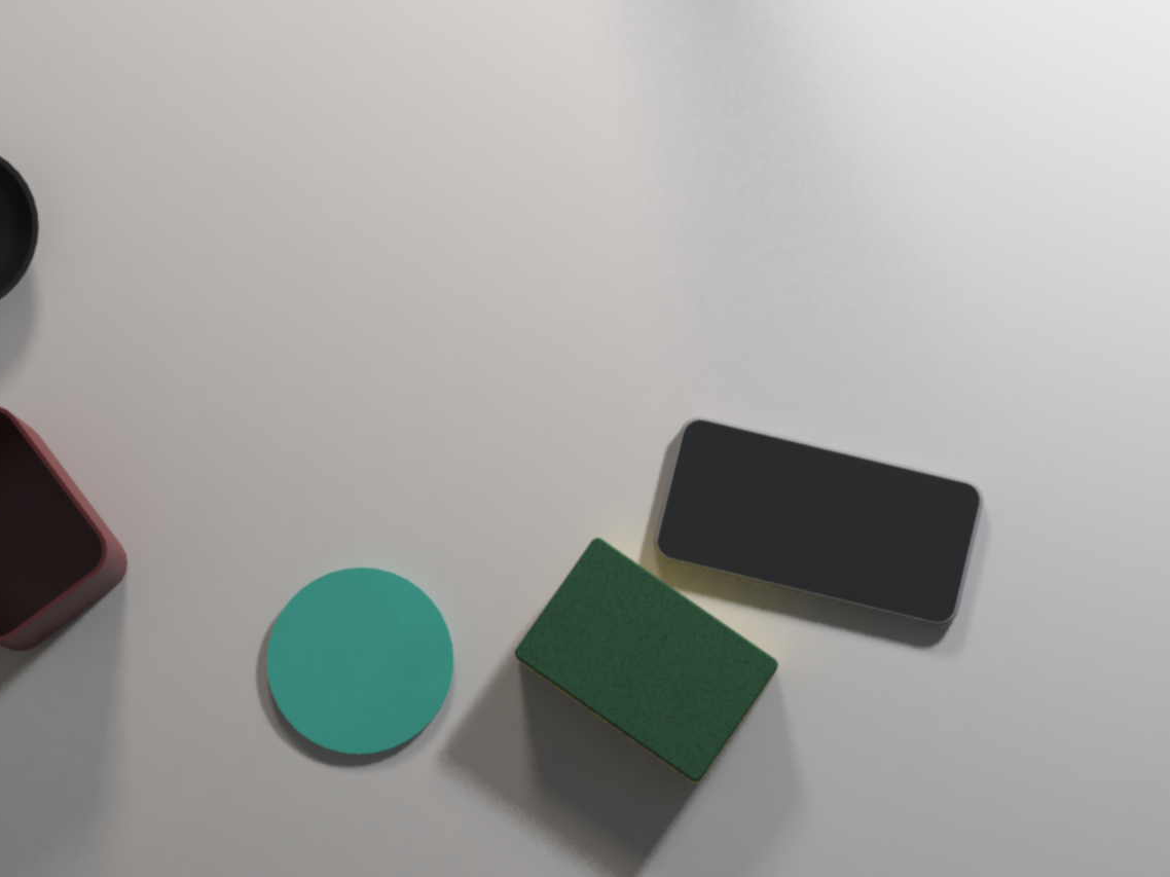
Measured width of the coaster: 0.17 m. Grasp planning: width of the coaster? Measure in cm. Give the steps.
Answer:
Real size = 17.0 cm (your figure)
No estimate is needed, so the answer is 17.0 cm.
